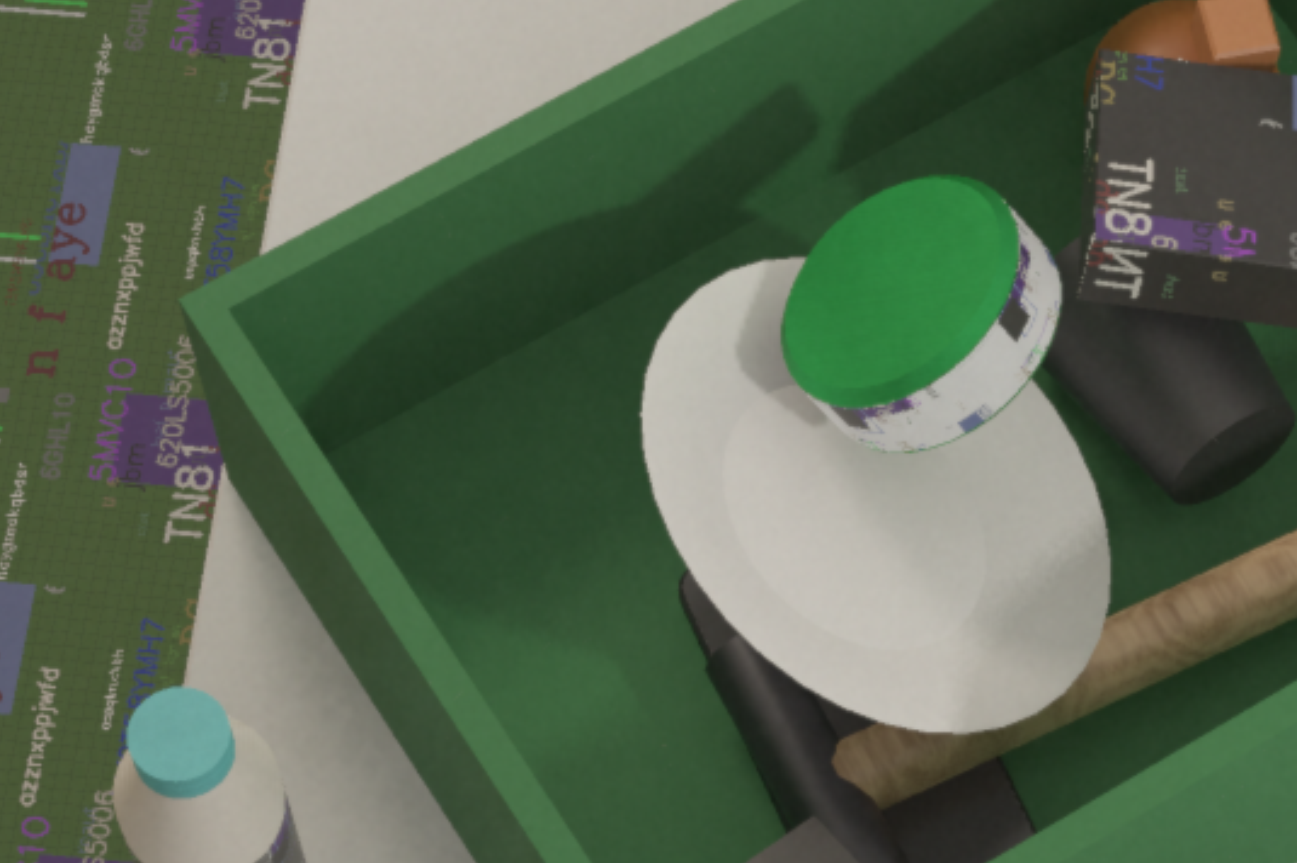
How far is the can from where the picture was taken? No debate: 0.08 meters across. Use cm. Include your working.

Actual size = 8.0 cm (your figure)
Edge pixels: (823, 411), (1017, 217)
Apparent size = sqrt((1017 - 823)^2 + (411 - 217)^2) = 274 px
Focal length: about 4890 px
Depth = focal length * actual size / apparent size = 4890 * 8.0 / 274 = 142.8 cm
